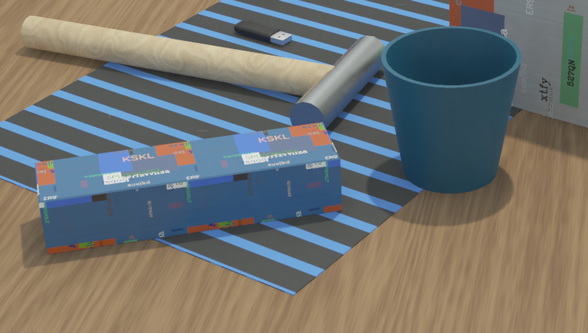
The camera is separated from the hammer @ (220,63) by 103.7 cm.
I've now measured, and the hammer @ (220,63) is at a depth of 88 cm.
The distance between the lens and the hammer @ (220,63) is 88 cm.
